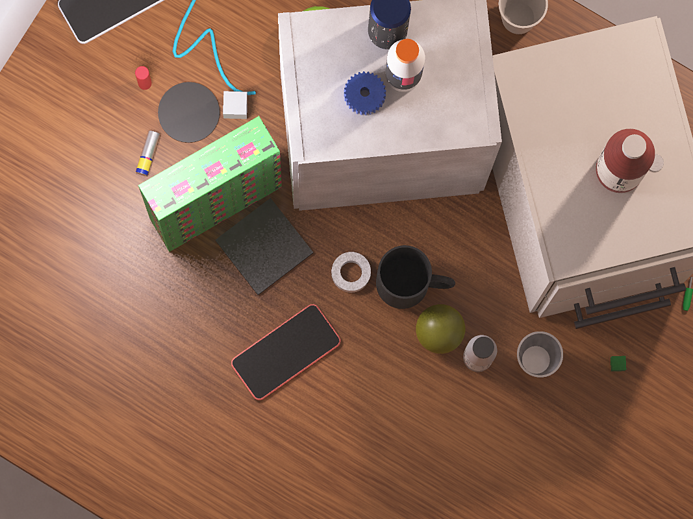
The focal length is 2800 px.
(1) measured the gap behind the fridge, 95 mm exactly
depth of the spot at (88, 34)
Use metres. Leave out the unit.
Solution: 4.14
